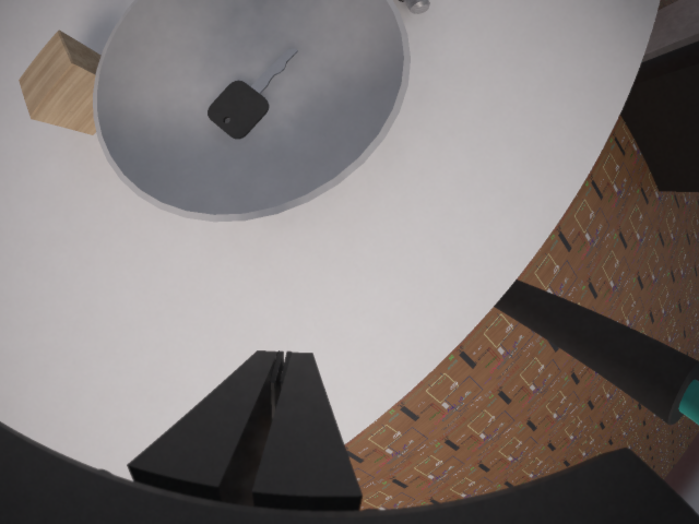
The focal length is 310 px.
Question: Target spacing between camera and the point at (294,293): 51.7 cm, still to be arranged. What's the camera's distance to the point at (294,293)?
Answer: approx. 17 cm

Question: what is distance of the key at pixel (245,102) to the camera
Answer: approx. 14.5 cm

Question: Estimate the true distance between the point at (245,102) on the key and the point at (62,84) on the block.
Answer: approx. 10.1 cm

